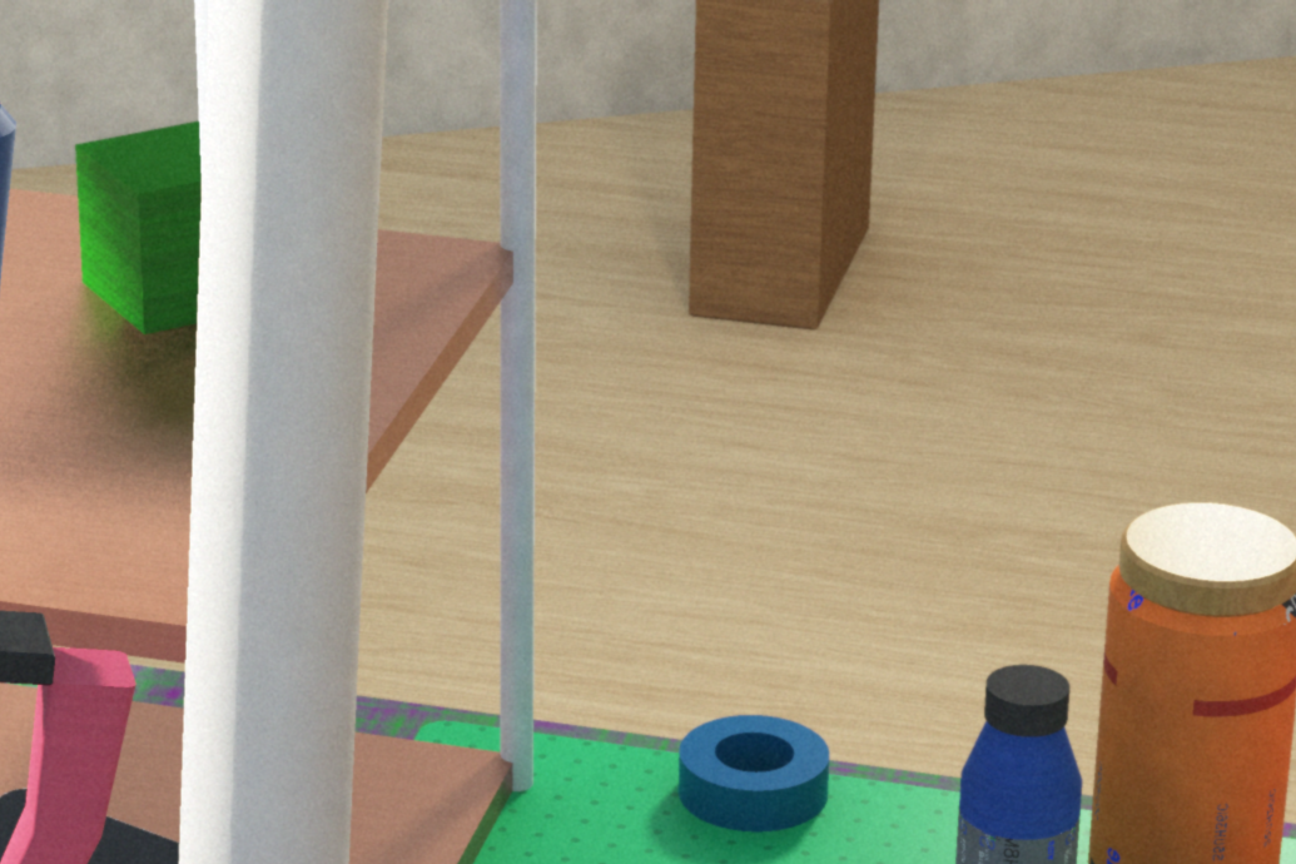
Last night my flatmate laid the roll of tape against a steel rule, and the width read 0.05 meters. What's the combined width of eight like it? 0.4 meters
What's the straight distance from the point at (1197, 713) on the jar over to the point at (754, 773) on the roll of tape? approximately 0.16 meters
